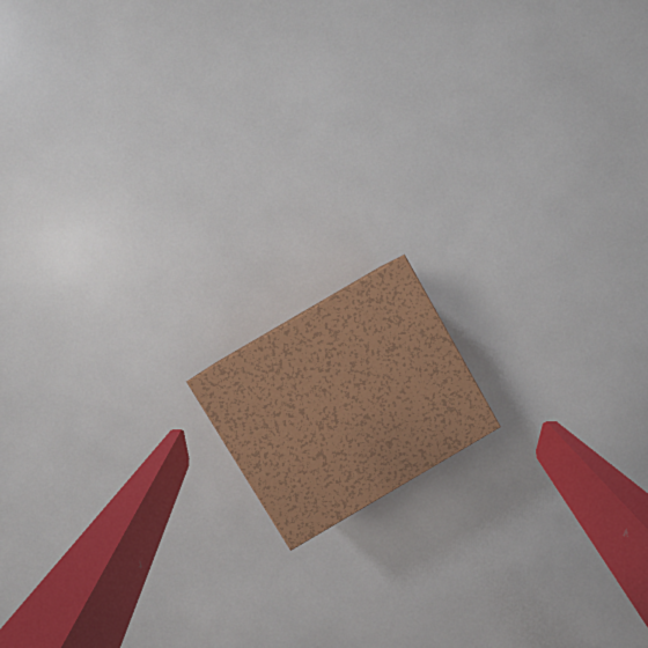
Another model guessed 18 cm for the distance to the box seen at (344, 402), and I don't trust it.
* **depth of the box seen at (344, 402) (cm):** 17.2
